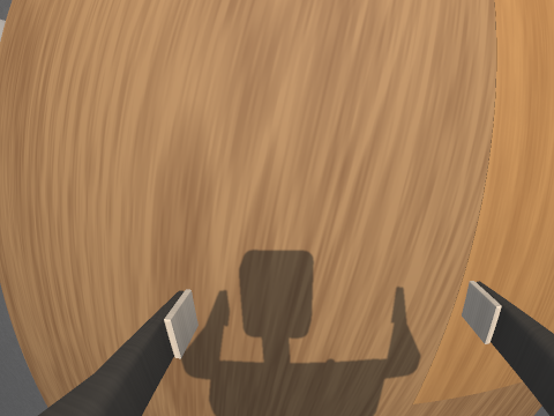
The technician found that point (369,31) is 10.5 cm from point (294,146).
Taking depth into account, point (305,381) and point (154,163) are 25.1 cm apart.
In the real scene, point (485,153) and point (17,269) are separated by 52.1 cm, point to point.
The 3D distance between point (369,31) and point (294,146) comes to 10.5 cm.
